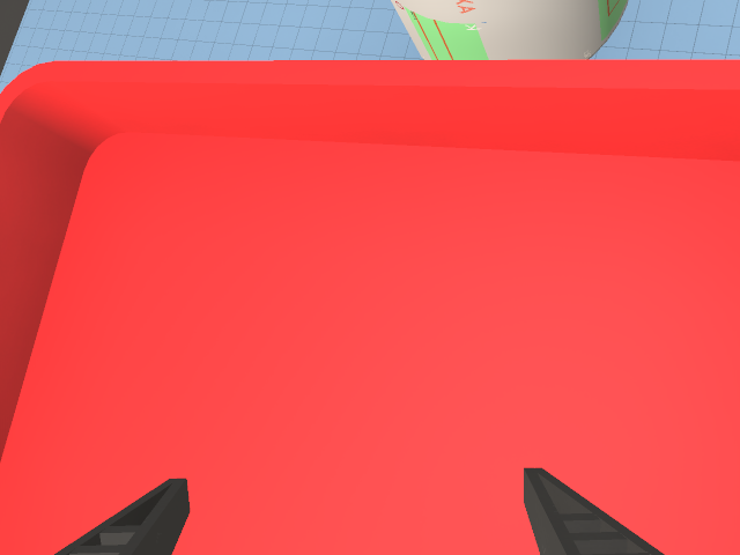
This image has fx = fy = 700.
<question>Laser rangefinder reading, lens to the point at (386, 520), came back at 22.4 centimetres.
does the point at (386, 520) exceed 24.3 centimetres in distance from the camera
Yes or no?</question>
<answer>no</answer>
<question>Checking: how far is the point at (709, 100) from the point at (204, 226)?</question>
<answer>Straight line: 18.4 centimetres.</answer>
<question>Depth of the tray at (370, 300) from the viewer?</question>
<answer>Depth: 24.4 centimetres.</answer>
